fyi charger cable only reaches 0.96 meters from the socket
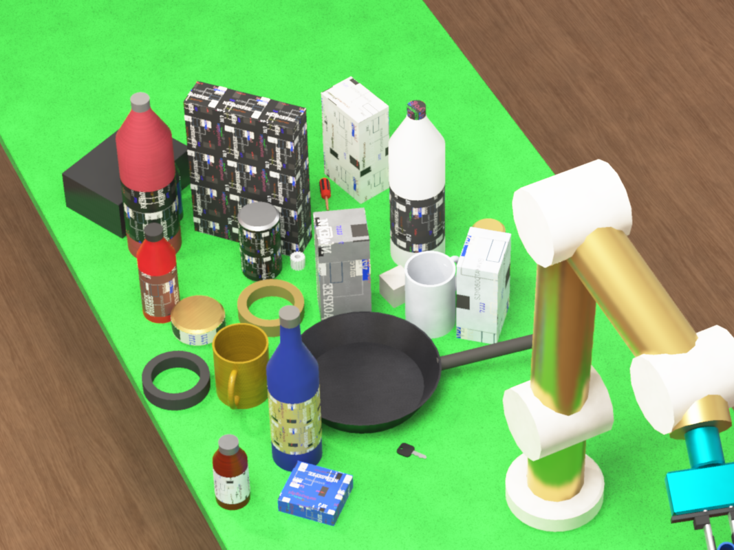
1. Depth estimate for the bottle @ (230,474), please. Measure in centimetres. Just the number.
396
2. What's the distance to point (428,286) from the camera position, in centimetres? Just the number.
418
